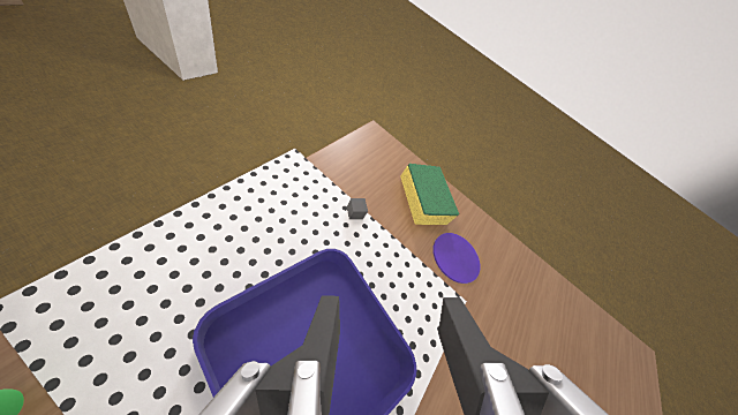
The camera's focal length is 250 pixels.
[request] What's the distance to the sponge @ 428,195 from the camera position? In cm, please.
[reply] approximately 44.7 cm
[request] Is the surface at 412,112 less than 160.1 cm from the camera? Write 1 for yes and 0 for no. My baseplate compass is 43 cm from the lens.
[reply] 0
